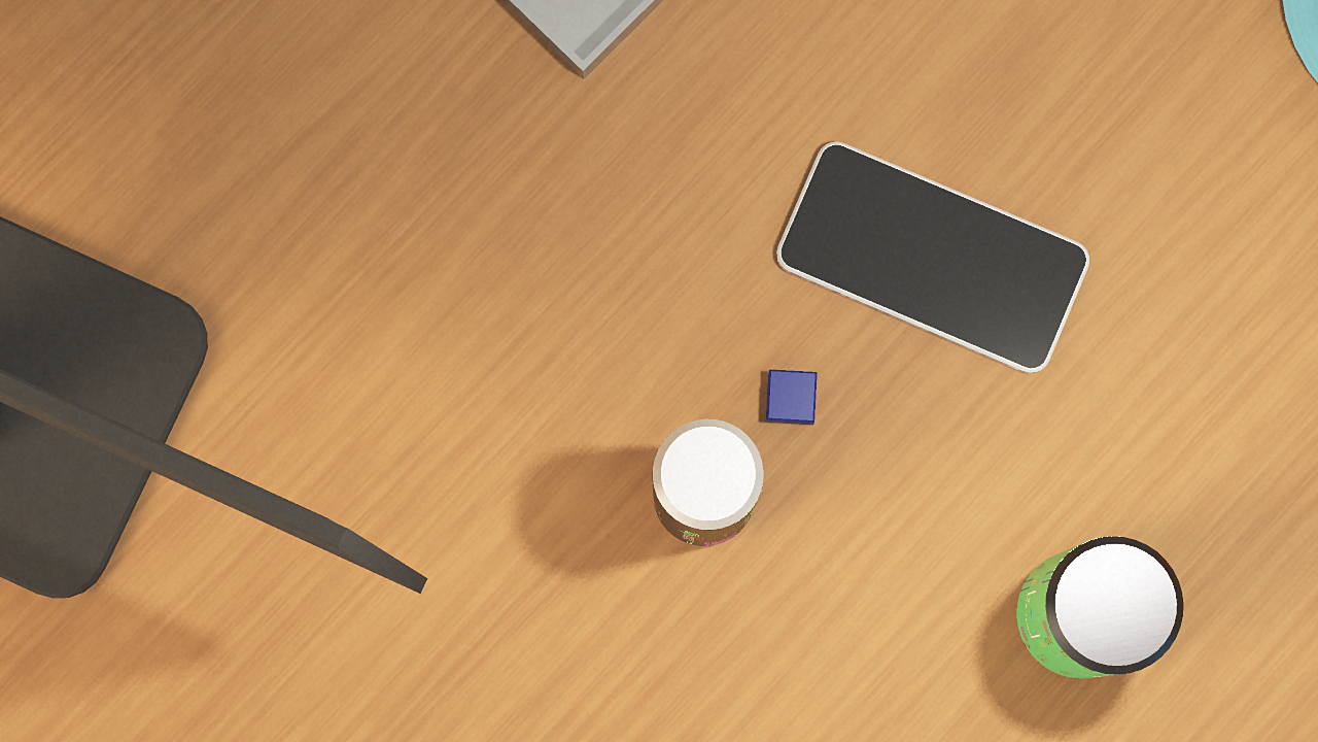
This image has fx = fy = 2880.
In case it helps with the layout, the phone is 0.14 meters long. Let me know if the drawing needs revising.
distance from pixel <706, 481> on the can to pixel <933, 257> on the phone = 0.2 meters
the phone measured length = 0.14 meters
